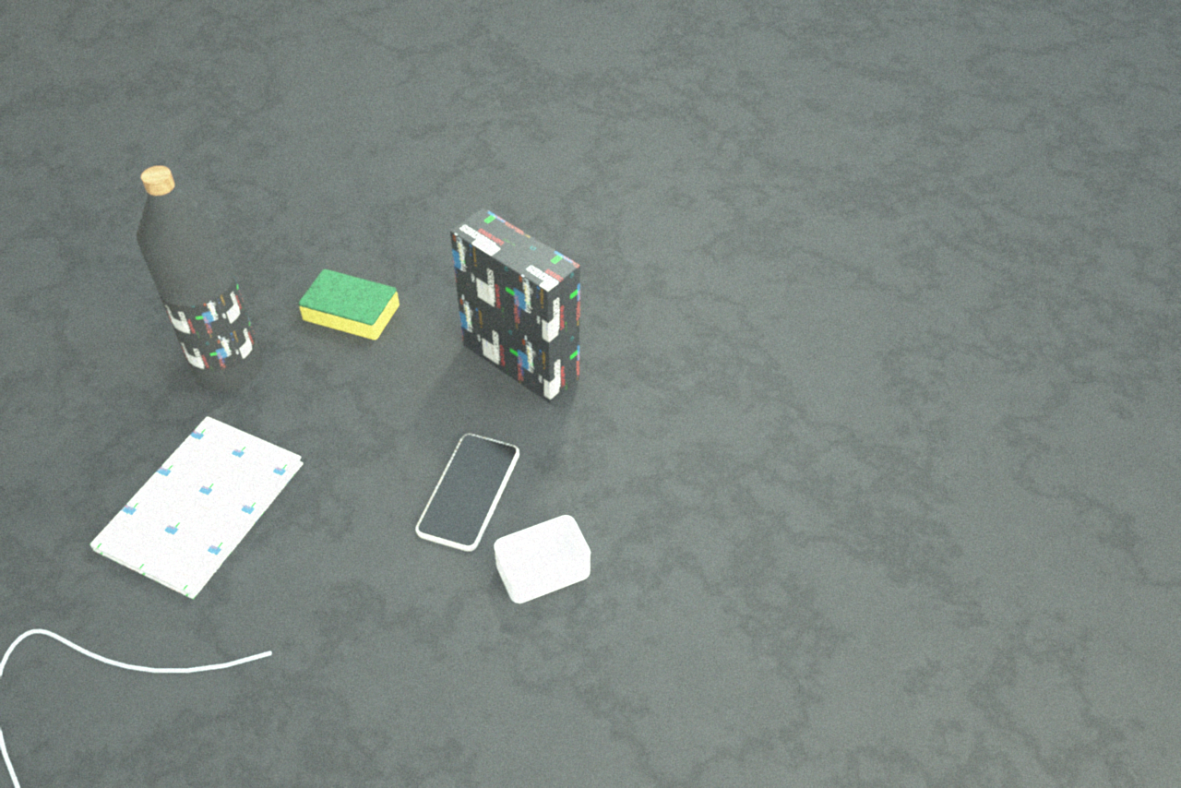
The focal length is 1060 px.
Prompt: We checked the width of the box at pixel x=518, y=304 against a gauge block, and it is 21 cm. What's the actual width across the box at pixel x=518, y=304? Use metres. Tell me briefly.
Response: 0.21 m

